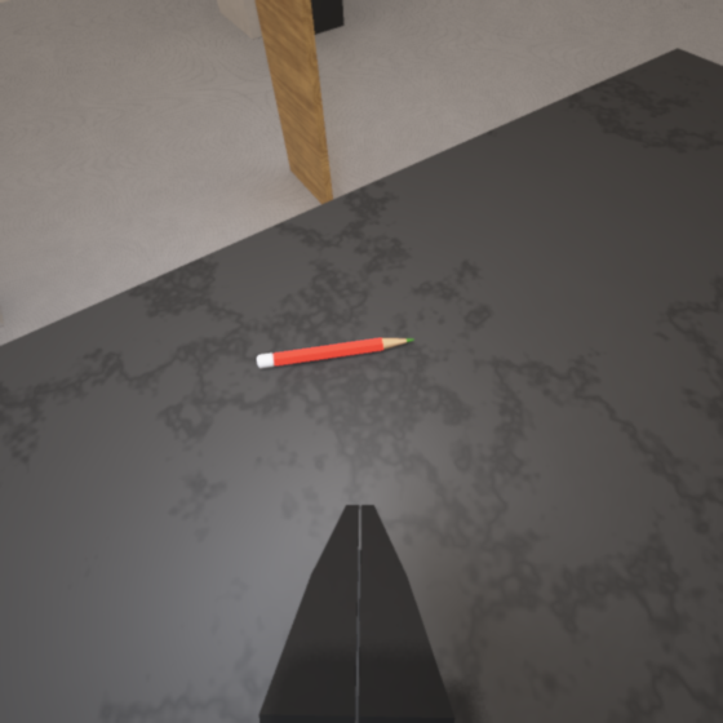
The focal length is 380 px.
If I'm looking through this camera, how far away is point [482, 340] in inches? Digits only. 10.9
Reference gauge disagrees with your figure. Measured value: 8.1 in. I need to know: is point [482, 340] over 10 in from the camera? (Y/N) N.
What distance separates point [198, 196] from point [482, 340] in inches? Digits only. 49.7
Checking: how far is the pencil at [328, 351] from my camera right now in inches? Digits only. 7.8
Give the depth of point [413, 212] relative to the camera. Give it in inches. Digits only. 10.2
